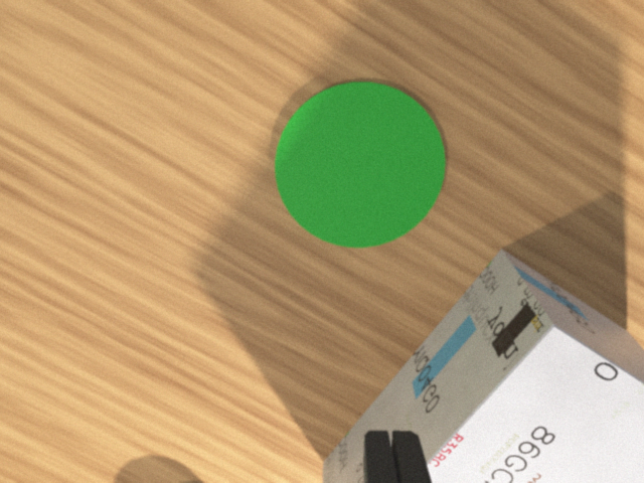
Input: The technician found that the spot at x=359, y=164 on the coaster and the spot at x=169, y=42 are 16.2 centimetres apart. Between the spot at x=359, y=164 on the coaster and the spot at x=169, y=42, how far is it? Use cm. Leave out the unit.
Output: 16.2
